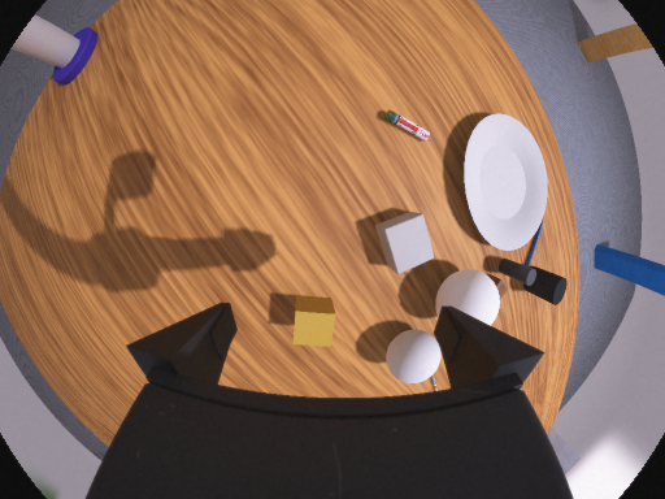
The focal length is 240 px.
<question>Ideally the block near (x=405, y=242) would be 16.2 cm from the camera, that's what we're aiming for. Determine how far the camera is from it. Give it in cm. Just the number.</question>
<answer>18.8</answer>
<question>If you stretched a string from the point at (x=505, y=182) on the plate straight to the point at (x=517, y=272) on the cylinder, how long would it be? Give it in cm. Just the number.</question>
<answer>10.3</answer>
